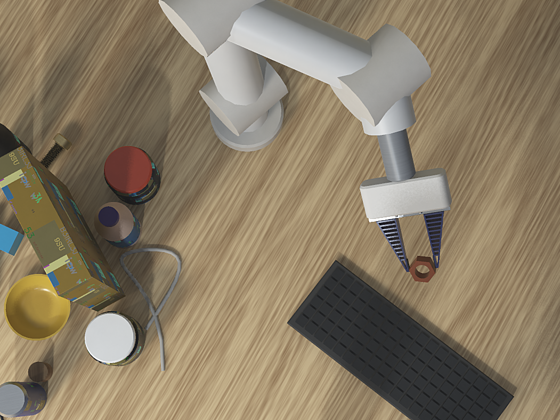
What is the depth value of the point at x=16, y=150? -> approx. 1.47 meters
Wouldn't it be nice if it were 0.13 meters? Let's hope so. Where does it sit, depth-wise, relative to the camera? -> approx. 1.47 meters
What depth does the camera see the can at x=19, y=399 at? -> approx. 1.59 meters
